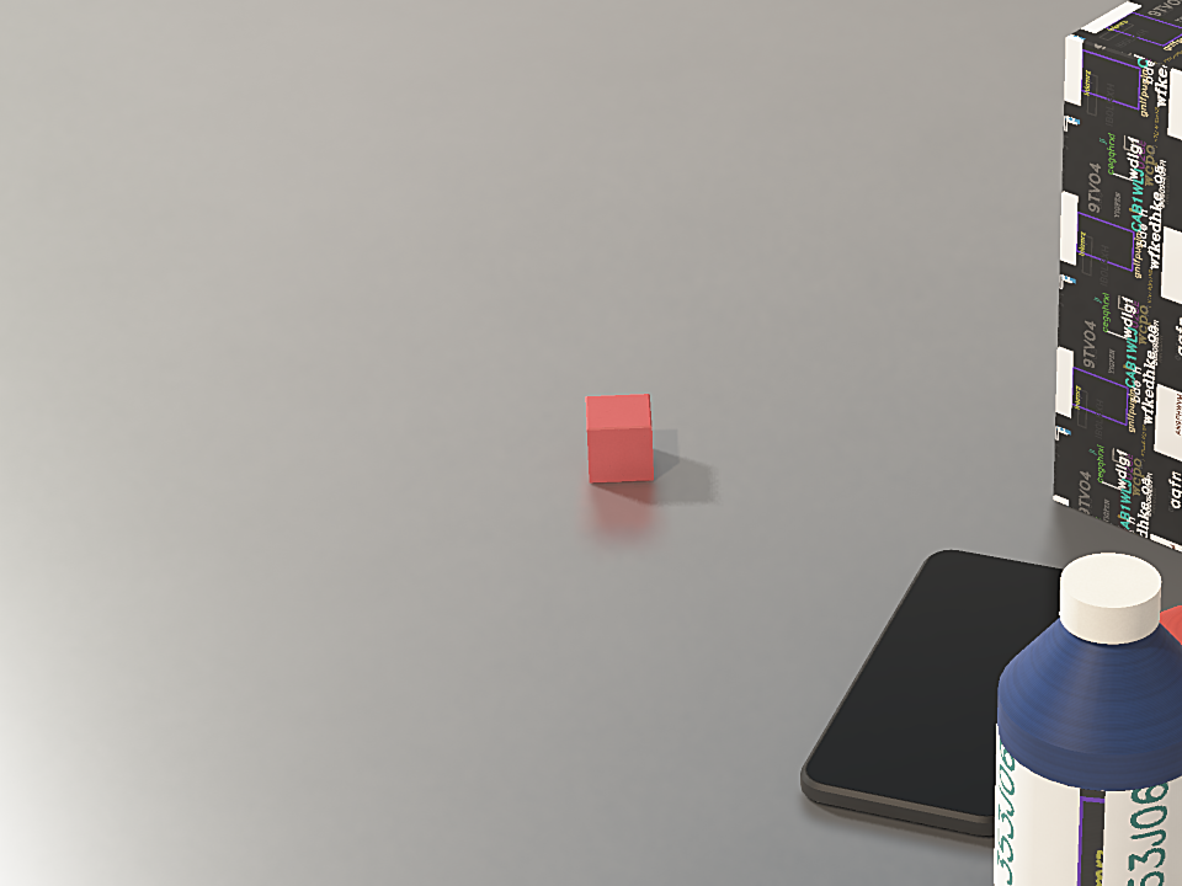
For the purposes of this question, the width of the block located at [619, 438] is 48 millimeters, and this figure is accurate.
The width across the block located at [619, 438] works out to 48 millimeters.
